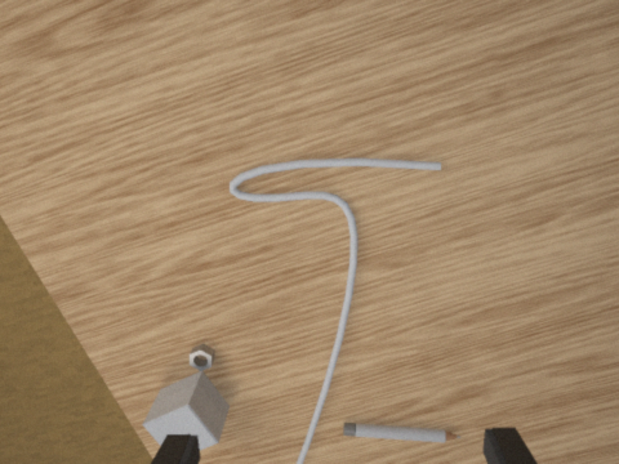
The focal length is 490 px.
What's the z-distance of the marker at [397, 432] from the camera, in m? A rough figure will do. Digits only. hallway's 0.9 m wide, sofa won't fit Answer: 0.45
